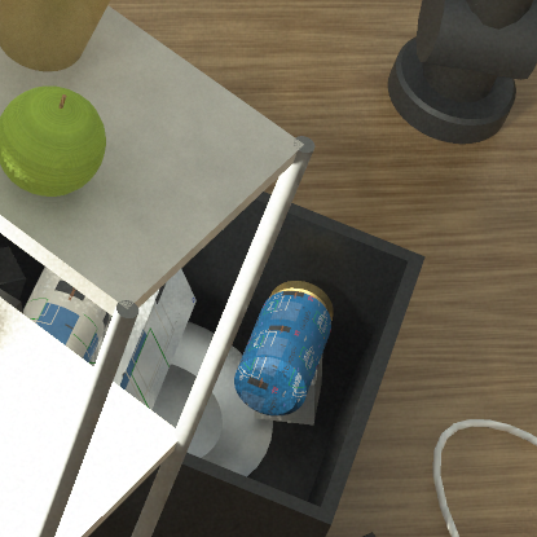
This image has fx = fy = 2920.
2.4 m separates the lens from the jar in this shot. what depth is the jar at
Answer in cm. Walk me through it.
Depth = 240.0 cm (from the question)
So the depth is 240.0 cm.
